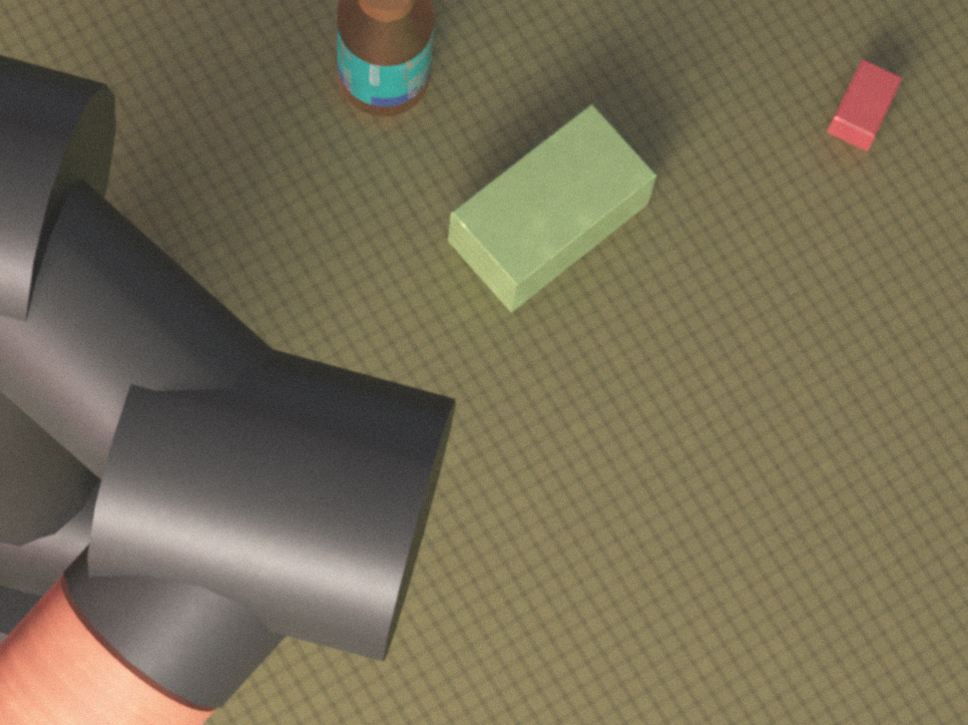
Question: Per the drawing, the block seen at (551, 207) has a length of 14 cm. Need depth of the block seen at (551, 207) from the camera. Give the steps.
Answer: Actual span = 14.0 cm (your figure)
Edges: (473, 269), (629, 145)
Span in pixels = √((629 - 473)² + (269 - 145)²) = 199 px
Focal length ≈ 2630 px
Depth = focal length · actual span / span in pixels = 2630 · 14.0 / 199 = 185.0 cm
